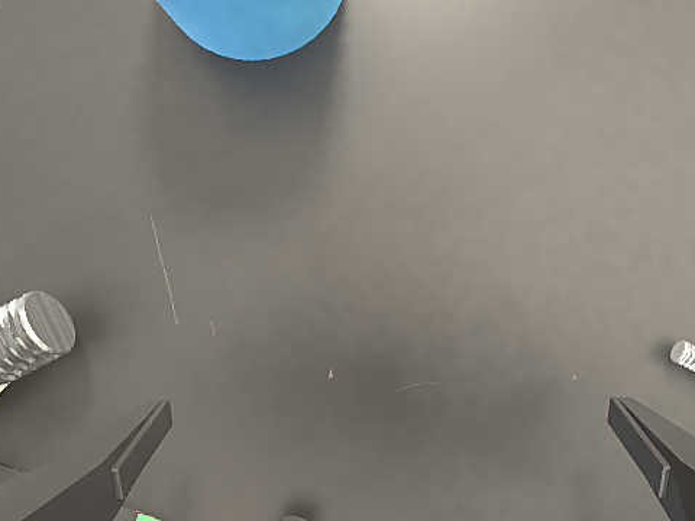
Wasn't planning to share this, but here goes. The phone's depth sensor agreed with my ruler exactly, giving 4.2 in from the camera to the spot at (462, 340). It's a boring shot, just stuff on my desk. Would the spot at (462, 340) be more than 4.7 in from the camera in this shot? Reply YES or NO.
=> NO
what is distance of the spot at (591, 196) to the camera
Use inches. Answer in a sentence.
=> The spot at (591, 196) has a depth from the camera of 4.1 in.
